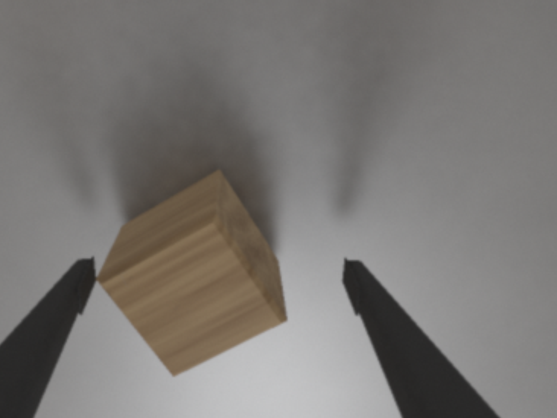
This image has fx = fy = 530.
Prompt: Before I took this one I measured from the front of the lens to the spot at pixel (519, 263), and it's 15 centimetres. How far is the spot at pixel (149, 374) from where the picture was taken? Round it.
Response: 16 centimetres

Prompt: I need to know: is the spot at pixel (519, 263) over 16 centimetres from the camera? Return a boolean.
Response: false

